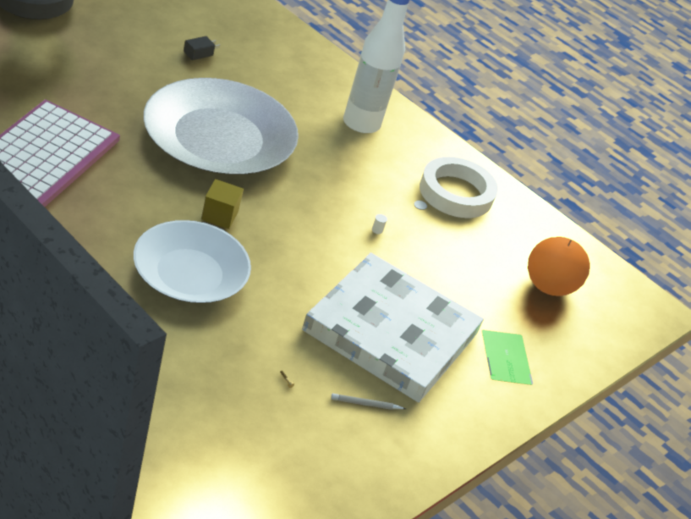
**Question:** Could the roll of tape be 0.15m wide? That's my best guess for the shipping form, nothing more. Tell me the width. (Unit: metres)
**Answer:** around 0.11m

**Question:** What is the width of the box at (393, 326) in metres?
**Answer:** around 0.17m

